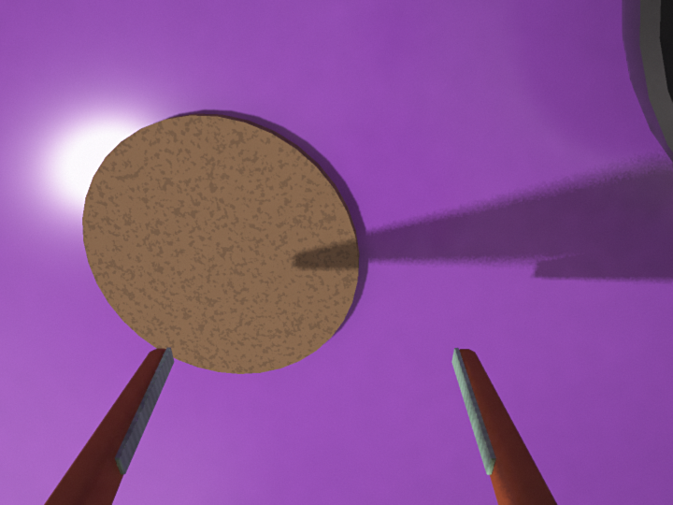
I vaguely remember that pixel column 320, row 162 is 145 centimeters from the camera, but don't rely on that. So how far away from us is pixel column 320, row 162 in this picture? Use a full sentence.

The z-distance from the camera to pixel column 320, row 162 is 13.4 centimeters.

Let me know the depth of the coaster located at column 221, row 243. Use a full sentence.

The range from the camera to the coaster located at column 221, row 243 is 14.4 centimeters.

